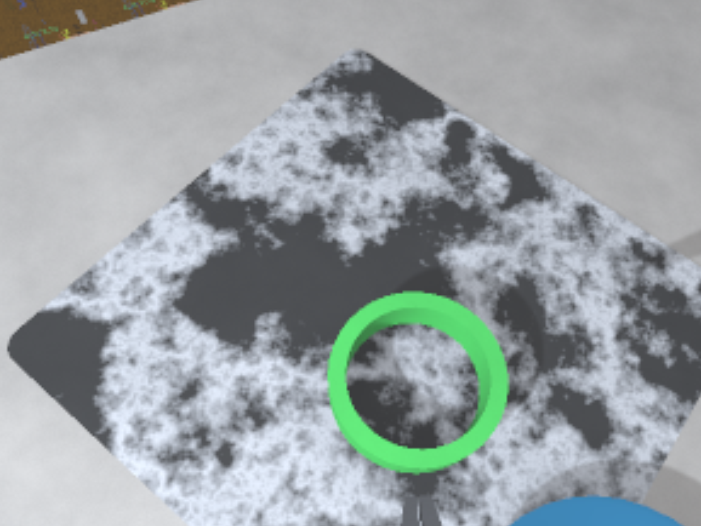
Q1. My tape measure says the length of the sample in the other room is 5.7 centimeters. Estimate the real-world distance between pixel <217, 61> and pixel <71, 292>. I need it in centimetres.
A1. Approx. 19.4cm

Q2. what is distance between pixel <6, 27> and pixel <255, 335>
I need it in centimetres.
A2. Approx. 152.6cm

